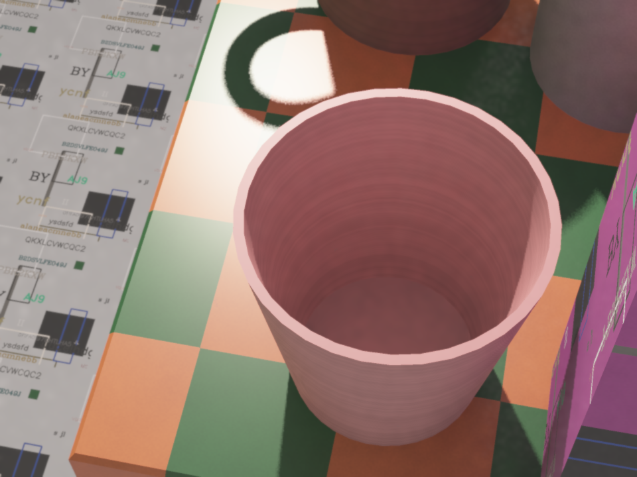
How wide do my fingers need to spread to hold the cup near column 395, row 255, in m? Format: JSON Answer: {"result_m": 0.09}
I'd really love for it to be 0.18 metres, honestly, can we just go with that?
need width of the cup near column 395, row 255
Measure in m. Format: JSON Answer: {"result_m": 0.09}
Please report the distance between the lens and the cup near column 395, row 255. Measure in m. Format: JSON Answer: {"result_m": 0.43}
